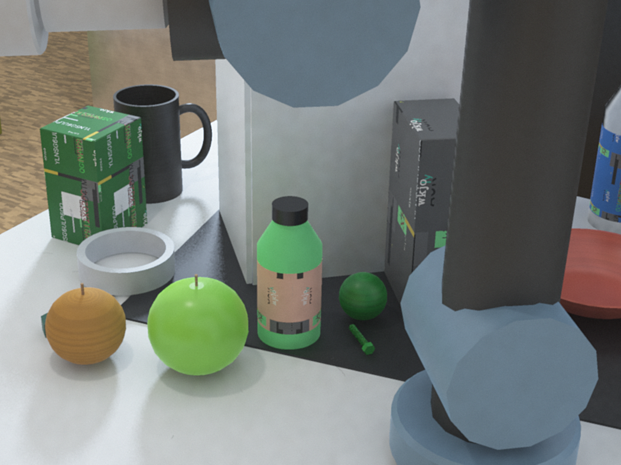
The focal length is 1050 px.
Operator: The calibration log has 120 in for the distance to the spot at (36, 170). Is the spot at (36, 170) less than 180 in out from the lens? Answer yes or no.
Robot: Yes
